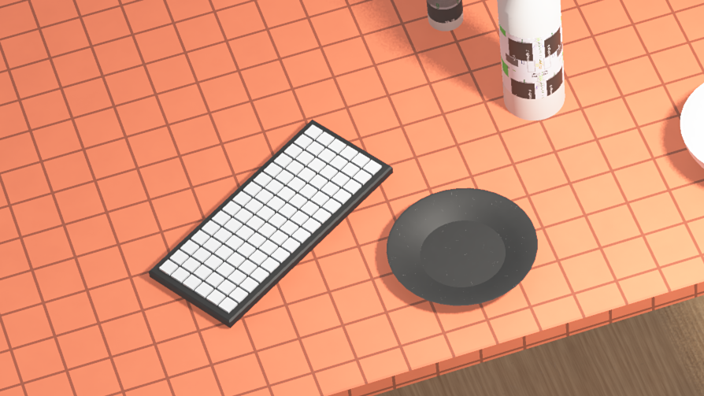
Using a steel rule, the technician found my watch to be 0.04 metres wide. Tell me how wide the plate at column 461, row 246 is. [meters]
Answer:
0.18 metres.
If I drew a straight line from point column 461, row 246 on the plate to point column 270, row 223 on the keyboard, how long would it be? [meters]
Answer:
0.23 metres.
